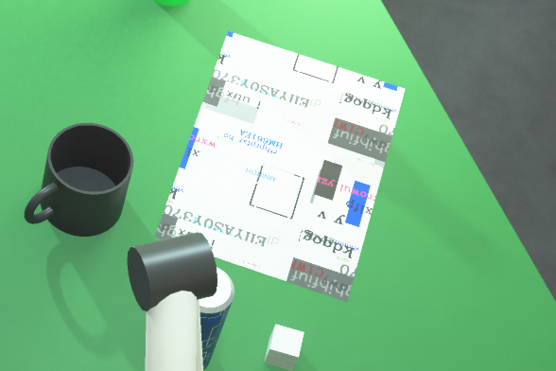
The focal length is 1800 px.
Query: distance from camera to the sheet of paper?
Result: The camera is separated from the sheet of paper by 195 cm.
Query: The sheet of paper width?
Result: Measured across, the sheet of paper comes to 21 cm.
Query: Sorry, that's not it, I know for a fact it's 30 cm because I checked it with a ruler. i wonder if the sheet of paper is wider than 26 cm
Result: Yes
